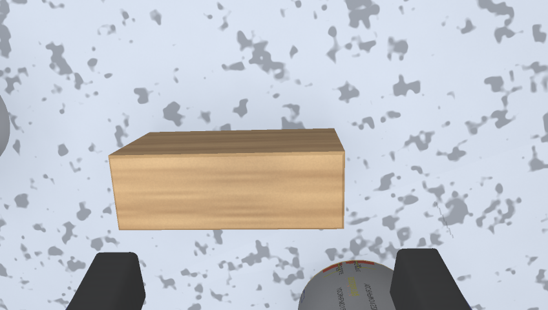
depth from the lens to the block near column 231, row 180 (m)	0.162
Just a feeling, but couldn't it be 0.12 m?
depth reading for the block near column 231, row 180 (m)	0.162
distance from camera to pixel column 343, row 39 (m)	0.193
